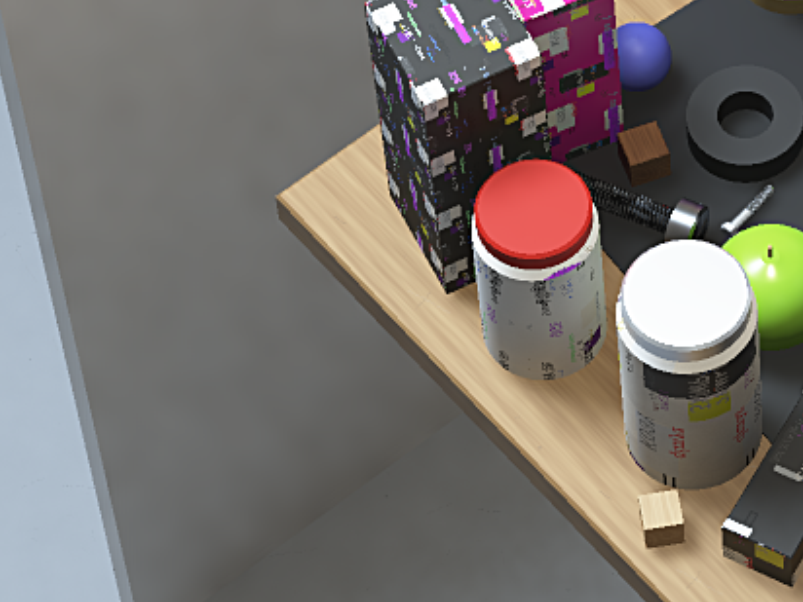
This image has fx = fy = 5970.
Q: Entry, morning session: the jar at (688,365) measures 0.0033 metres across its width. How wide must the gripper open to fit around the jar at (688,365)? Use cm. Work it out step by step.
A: 0.0033 metres can't be right, so I'll go by the picture.
Depth: about 317.5 cm
Edges: (620, 367), (759, 360)
Size in pixels = sqrt((759 - 620)^2 + (367 - 360)^2) = 139 px
True size = depth * size in pixels / focal length = 317.5 * 139 / 5970 = 7.4 cm
